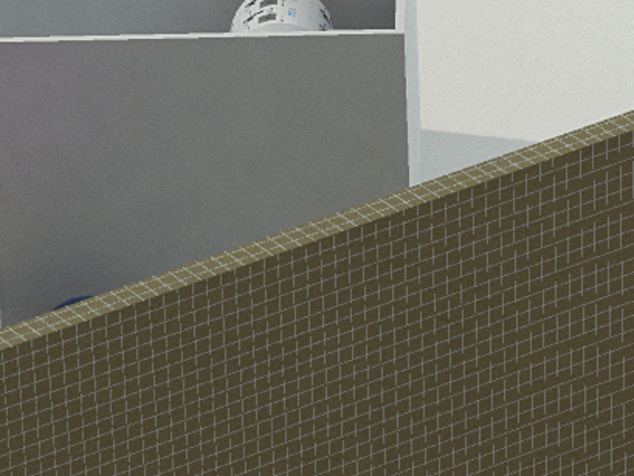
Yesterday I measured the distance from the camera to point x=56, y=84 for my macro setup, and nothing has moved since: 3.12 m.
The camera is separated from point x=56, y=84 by 3.12 m.
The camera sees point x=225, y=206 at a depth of 3.15 m.
